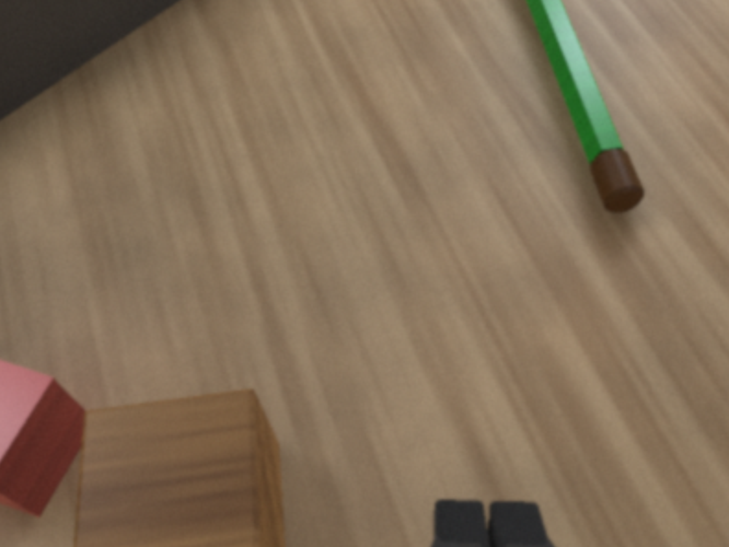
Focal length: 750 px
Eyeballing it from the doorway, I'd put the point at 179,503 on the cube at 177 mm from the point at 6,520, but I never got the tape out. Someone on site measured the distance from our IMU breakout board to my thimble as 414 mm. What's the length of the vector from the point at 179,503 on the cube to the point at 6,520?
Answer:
~56 mm
